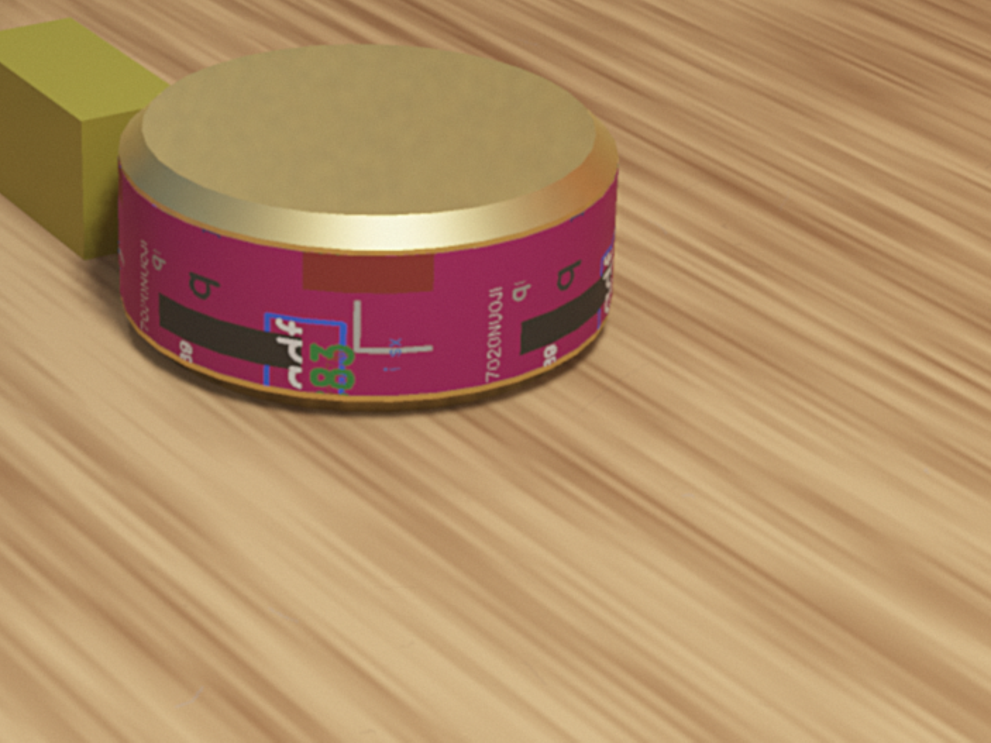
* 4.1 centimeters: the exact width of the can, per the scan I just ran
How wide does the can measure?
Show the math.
Real size ≈ 4.1 cm (from the question)
So the width is 4.1 cm.
